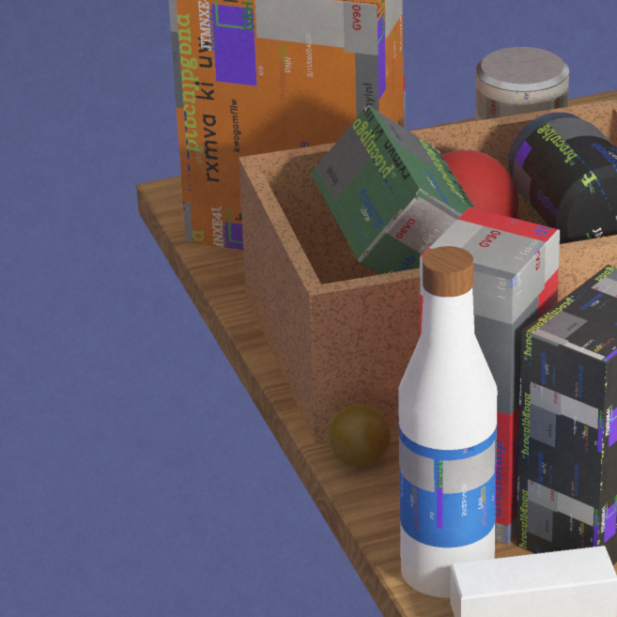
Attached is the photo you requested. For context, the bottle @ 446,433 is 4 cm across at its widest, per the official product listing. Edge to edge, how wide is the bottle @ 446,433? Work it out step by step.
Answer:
Physical size = 4.0 cm, as given
So the width is 4.0 cm.
